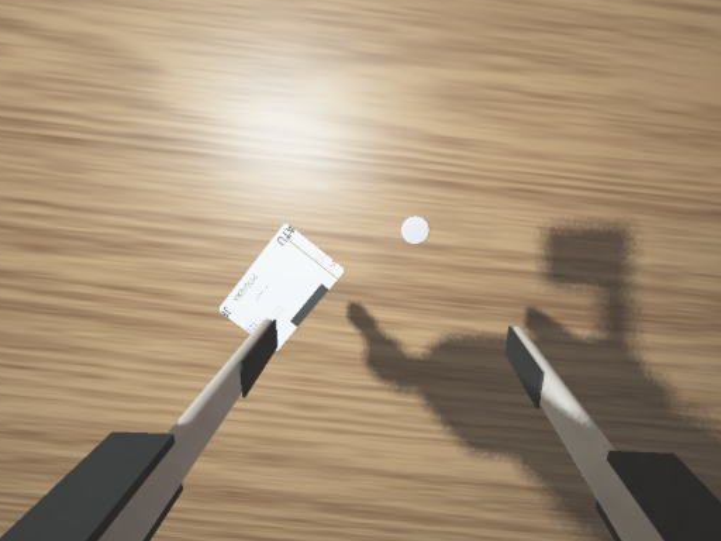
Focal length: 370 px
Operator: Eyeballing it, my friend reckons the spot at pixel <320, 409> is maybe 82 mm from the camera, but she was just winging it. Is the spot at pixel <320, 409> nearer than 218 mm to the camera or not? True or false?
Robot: False.
